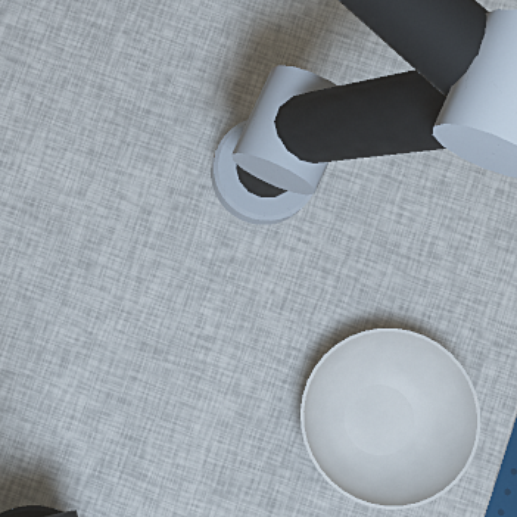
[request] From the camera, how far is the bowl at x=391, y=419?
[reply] 1.51 m
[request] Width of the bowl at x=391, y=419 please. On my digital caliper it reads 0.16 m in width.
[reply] 0.16 m
